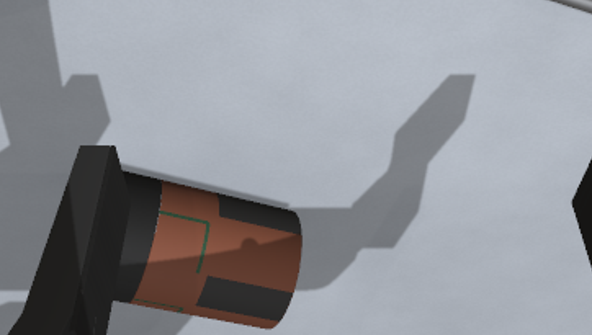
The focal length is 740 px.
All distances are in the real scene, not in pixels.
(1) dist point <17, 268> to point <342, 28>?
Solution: 14.5 centimeters
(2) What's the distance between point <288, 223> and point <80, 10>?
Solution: 8 centimeters
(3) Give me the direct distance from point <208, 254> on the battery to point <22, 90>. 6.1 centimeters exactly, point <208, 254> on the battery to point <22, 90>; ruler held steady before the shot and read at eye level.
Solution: 6.1 centimeters
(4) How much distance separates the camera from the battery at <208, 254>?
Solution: 18.9 centimeters
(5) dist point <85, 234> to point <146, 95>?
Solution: 7.1 centimeters
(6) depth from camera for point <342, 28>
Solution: 16.2 centimeters
